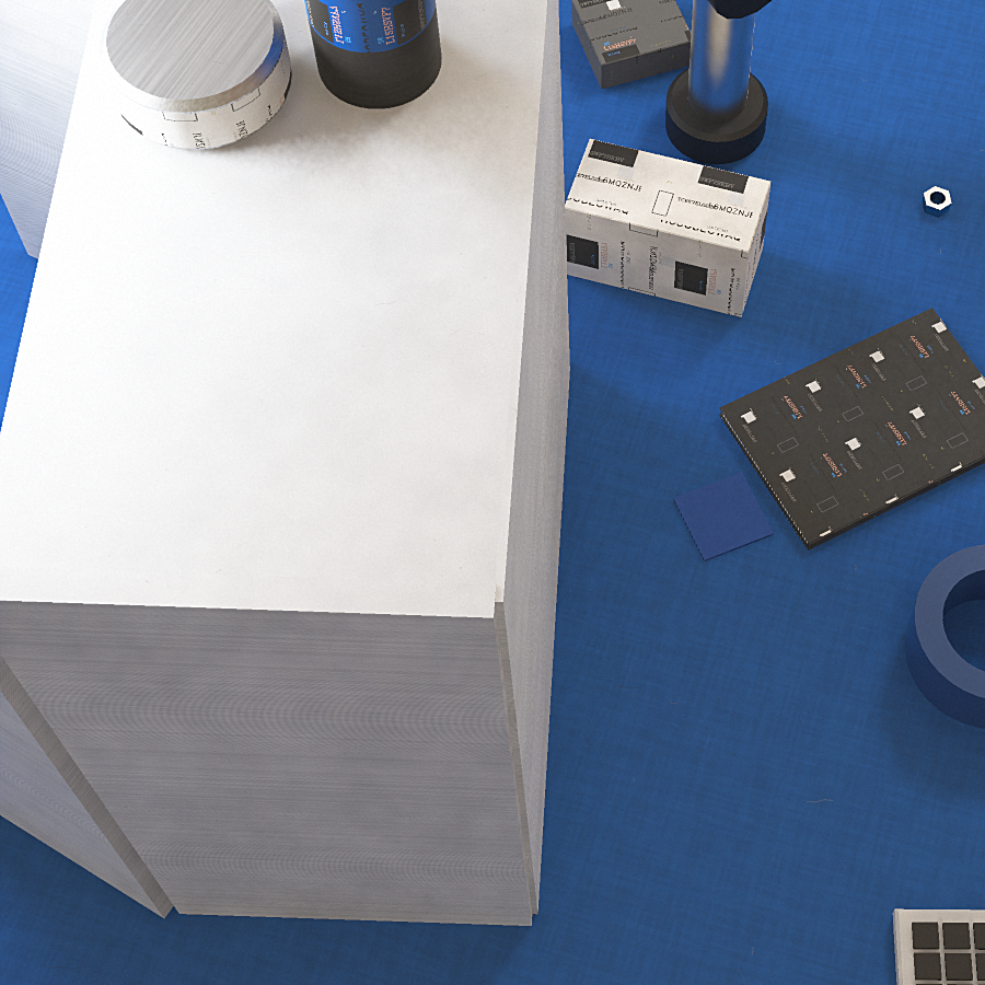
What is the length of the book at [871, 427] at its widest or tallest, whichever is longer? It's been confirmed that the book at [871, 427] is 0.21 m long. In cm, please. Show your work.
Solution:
True size ~ 21.0 cm (given)
There's nothing to calculate: the length is 21.0 cm.
